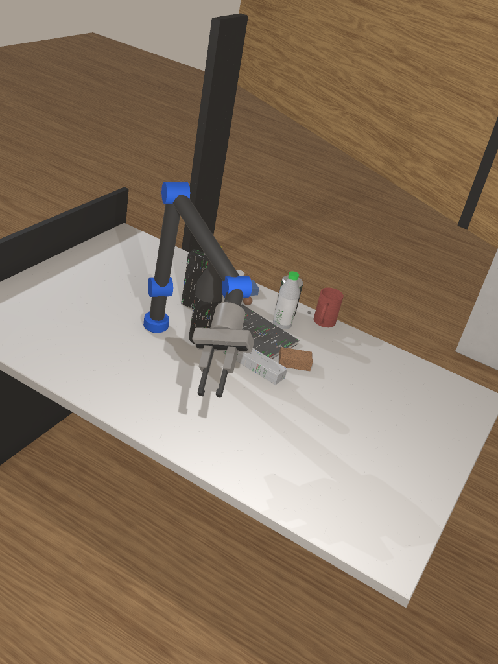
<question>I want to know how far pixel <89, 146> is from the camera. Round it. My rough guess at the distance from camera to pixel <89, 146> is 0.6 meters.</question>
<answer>approximately 5 meters</answer>
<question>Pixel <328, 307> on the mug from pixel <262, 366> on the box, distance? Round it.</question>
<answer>approximately 0.4 meters</answer>
